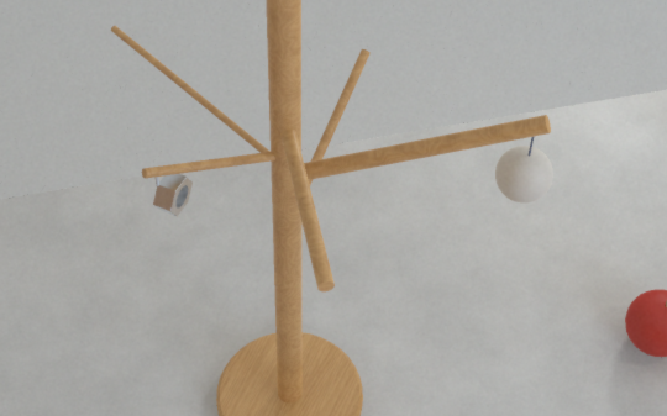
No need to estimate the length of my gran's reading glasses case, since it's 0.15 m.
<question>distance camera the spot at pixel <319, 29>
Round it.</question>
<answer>about 2.38 m</answer>
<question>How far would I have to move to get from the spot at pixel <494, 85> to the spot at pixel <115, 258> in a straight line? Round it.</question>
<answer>about 1.18 m</answer>
